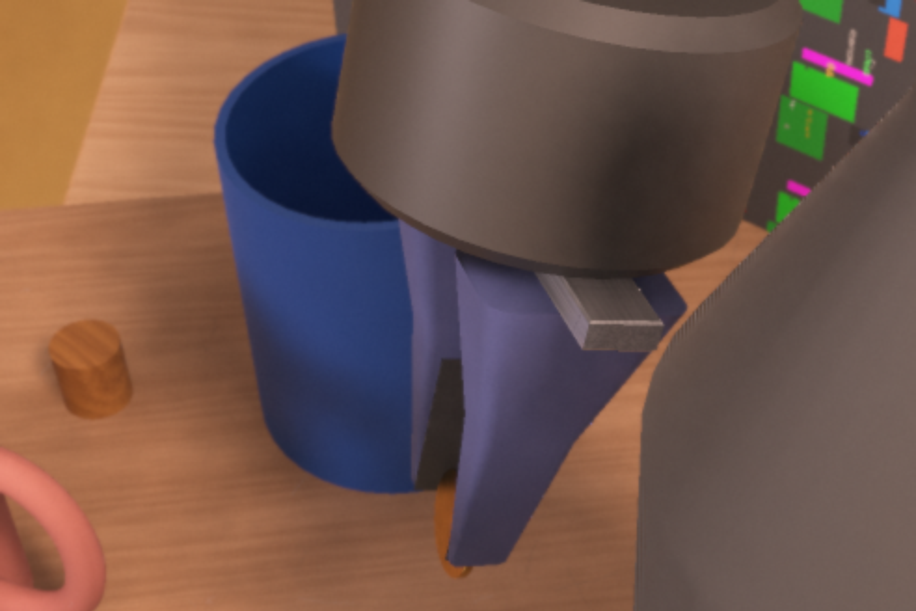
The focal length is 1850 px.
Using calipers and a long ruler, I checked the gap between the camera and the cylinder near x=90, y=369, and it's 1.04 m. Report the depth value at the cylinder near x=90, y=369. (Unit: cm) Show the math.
Distance from the camera = 104.0 cm (as stated)
There's nothing to calculate: the depth is 104.0 cm.
